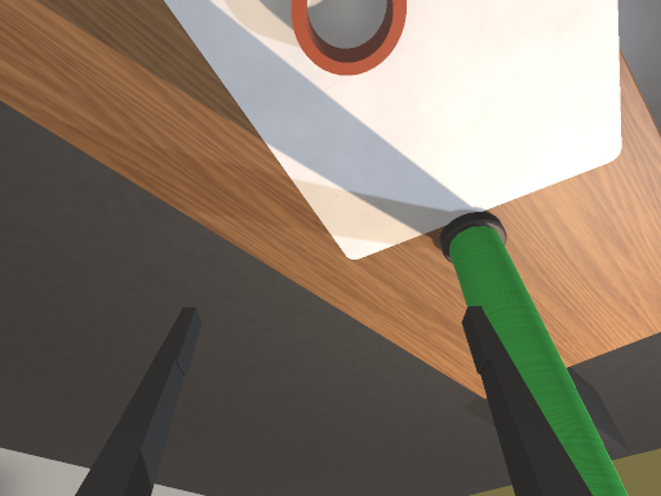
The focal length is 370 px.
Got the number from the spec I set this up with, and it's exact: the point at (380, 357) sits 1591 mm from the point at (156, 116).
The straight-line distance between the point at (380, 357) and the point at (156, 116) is 1591 mm.
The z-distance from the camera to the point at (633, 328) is 530 mm.
